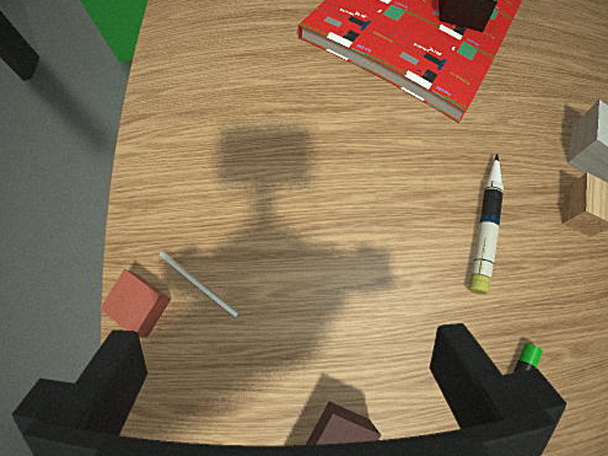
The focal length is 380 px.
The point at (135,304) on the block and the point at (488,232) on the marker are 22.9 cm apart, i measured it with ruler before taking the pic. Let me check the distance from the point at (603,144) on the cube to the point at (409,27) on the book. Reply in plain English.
It comes to 17.9 cm.
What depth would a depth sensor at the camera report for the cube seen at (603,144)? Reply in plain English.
That's 21.8 cm.
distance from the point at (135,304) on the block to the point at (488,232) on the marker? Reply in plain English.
From what you told me, 22.9 cm.
